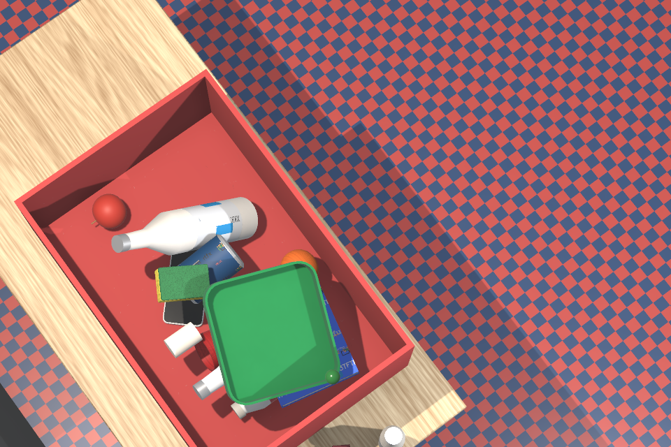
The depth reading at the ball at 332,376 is 305 centimeters.
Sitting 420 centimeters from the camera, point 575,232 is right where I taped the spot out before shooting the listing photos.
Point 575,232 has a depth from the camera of 420 centimeters.
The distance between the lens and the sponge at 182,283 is 304 centimeters.
